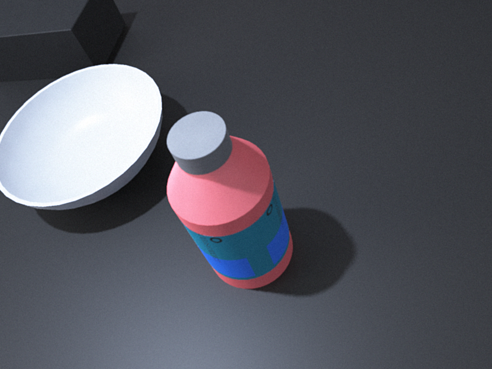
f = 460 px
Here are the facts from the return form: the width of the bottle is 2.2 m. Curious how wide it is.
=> I think there's been a mix-up: it looks like 2.2 in, not 2.2 m.
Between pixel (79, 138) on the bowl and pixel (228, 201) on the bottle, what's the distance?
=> I'd say 9.6 in.
